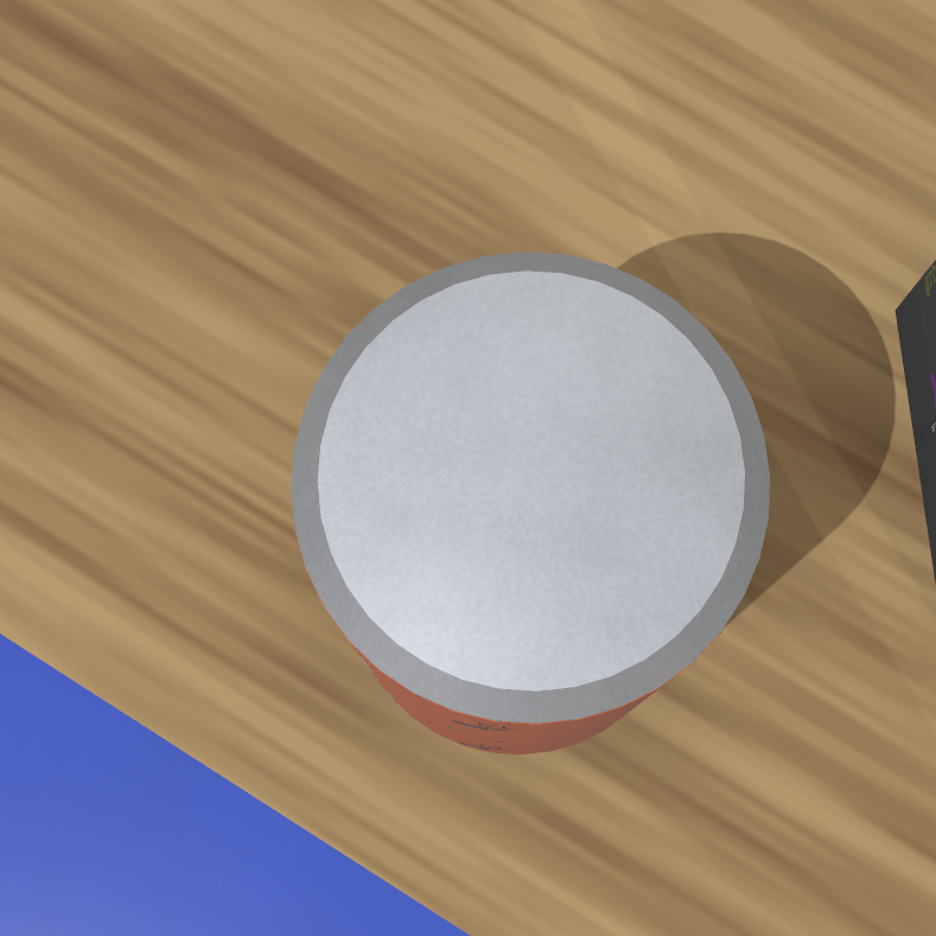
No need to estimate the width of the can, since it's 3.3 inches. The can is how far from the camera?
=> That's 12.6 inches.
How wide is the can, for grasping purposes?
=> 3.3 inches
